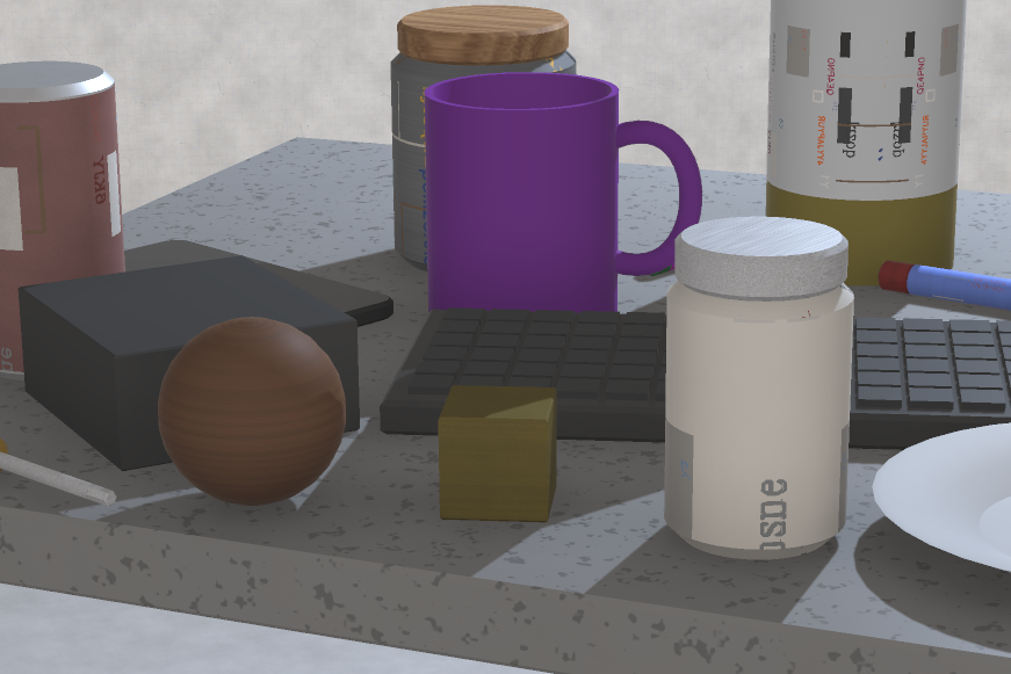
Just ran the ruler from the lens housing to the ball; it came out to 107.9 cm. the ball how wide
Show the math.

Depth: about 107.9 cm, as given
Opposite edges: (158, 411), (345, 411)
Size in pixels = 345 - 158 = 187 px
Focal length: about 2620 px
Actual size = depth * size in pixels / focal length = 107.9 * 187 / 2620 = 7.7 cm
